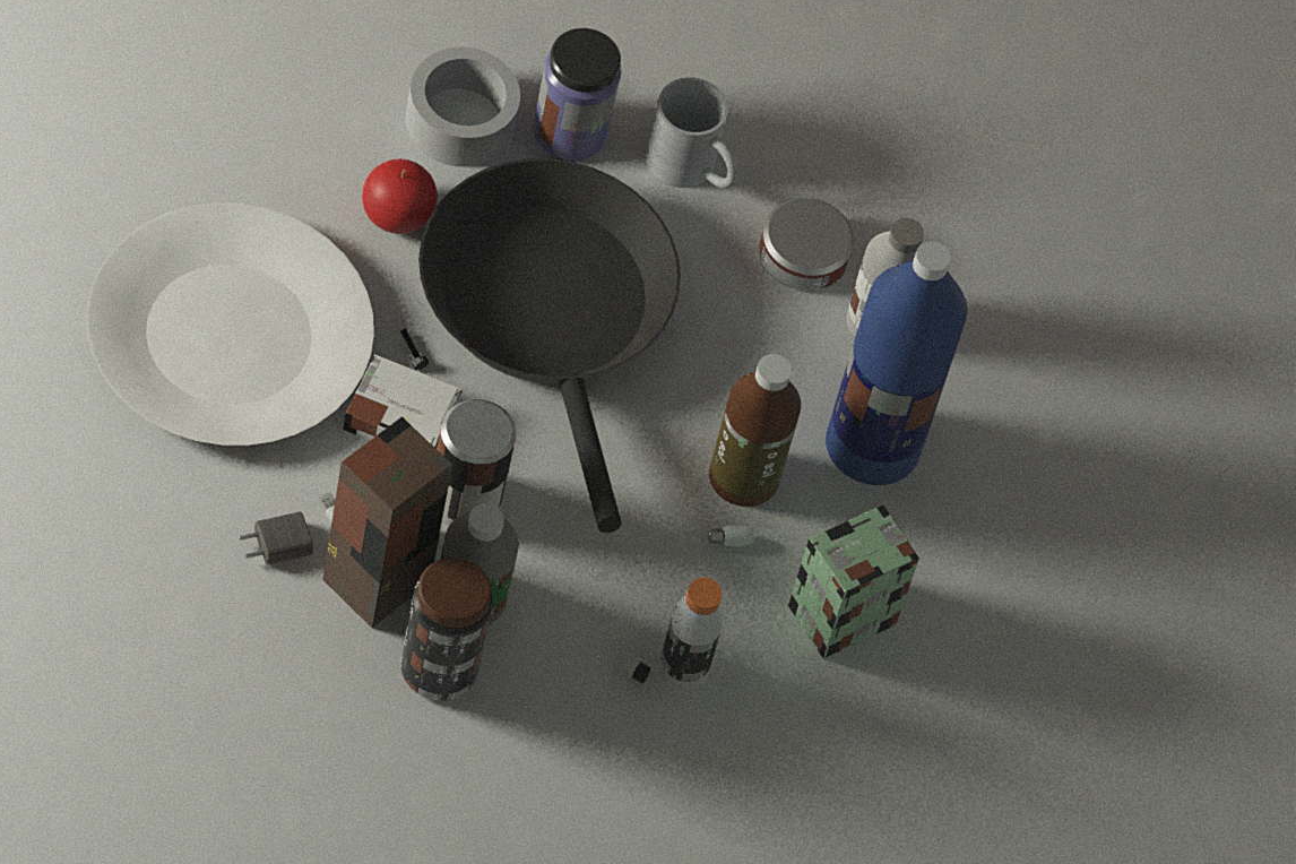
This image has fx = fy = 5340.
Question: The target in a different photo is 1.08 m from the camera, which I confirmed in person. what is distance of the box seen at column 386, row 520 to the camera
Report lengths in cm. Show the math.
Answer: Real span ≈ 9.6 cm
Edges: (334, 511), (439, 532)
Span in pixels = √((439 - 334)² + (532 - 511)²) = 107 px
Distance = focal length × real span / span in pixels = 5340 × 9.6 / 107 = 479.1 cm
